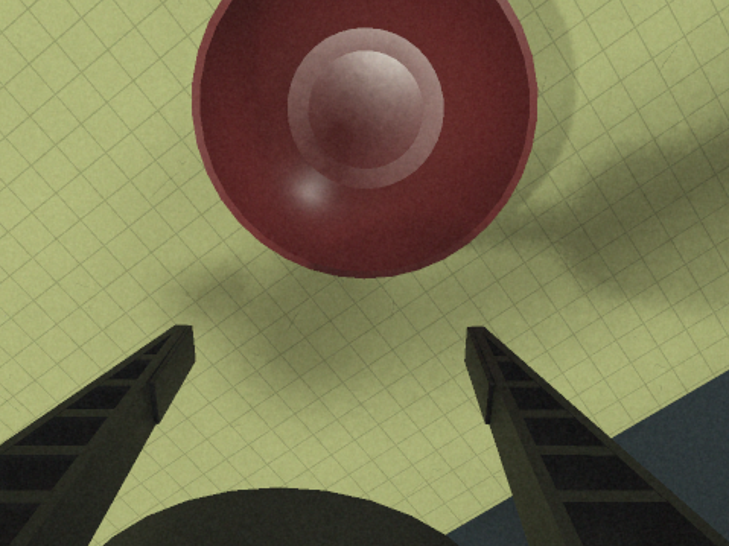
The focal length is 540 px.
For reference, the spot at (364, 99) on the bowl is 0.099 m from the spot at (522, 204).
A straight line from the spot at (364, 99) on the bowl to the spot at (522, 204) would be 0.099 m long.
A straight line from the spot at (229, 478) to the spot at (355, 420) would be 0.087 m long.
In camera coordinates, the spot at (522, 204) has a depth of 0.282 m.
